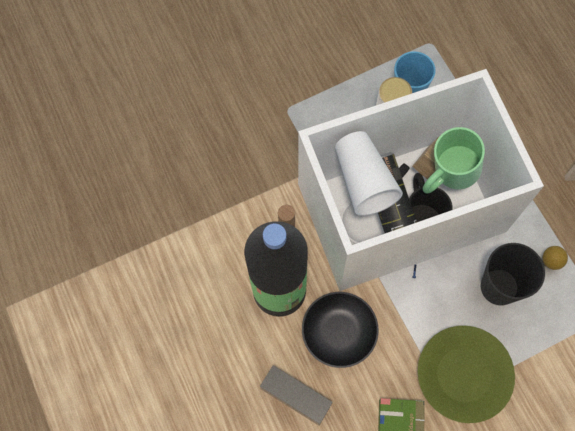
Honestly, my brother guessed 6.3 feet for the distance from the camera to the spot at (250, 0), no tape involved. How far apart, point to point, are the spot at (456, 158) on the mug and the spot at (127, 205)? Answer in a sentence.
My estimate is 4.1 feet.
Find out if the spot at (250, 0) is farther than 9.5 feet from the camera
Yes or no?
No.
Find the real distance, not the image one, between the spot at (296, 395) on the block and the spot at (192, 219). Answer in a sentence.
It's about 3.6 feet.
